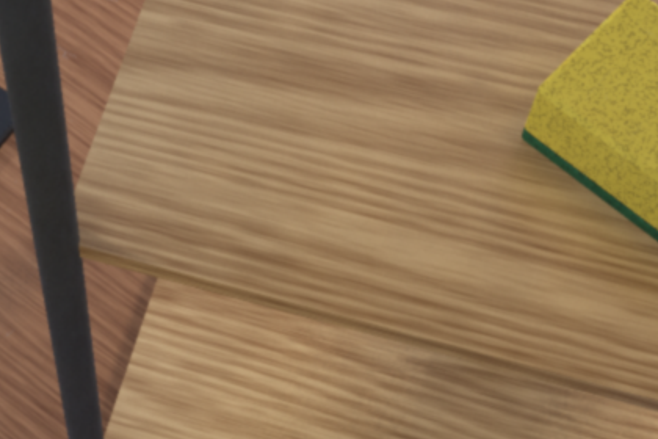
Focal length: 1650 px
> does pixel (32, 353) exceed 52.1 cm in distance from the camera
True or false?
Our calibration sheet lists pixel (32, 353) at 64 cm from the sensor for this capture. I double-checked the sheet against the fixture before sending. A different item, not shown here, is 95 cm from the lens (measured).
True
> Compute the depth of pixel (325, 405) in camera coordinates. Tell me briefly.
63.3 cm from the camera.
